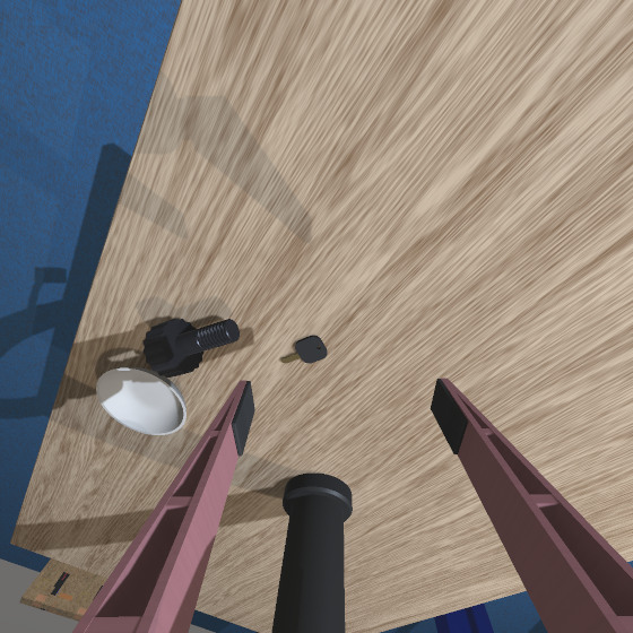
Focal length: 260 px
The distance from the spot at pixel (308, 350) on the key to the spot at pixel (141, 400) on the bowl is 7.9 inches.
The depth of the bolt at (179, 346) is 8.5 inches.
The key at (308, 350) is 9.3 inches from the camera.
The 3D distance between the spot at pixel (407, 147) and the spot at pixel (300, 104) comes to 2.8 inches.
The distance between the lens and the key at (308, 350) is 9.3 inches.
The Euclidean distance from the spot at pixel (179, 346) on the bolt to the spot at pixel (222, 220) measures 4.1 inches.
